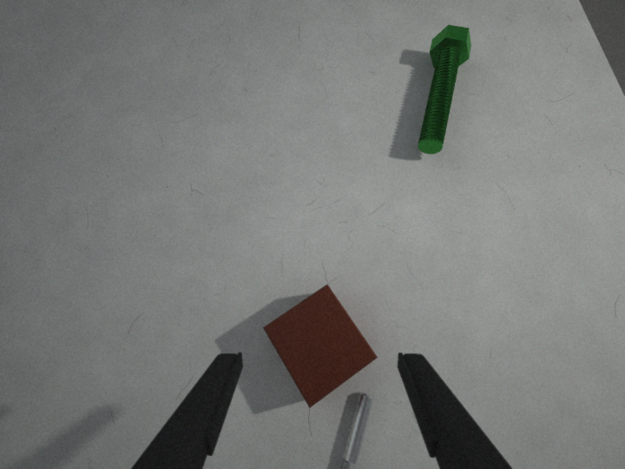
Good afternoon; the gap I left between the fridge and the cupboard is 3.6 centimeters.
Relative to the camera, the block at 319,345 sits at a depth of 18.5 centimeters.
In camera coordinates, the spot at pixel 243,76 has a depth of 30.1 centimeters.
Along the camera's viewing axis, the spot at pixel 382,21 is 31.8 centimeters out.
